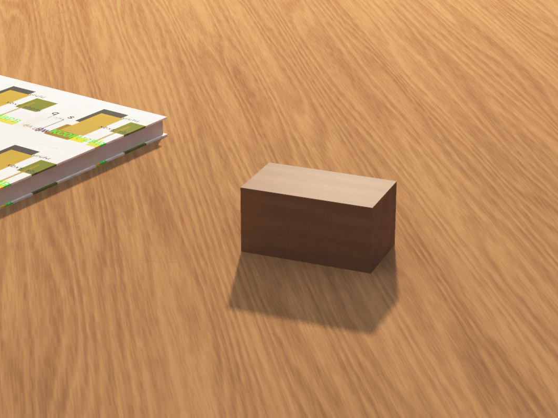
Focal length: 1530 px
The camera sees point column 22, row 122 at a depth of 0.857 metres.
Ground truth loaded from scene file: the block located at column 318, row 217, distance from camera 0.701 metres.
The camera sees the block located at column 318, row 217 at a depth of 0.701 metres.
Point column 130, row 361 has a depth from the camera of 0.625 metres.
